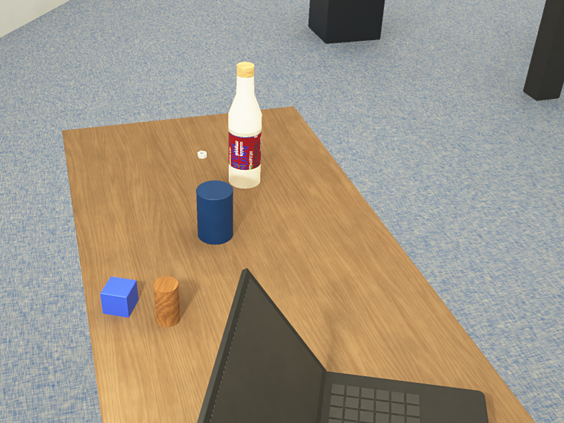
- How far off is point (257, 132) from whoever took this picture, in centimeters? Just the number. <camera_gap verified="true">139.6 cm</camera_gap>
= 139.6
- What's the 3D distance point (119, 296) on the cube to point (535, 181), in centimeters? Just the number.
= 247.7
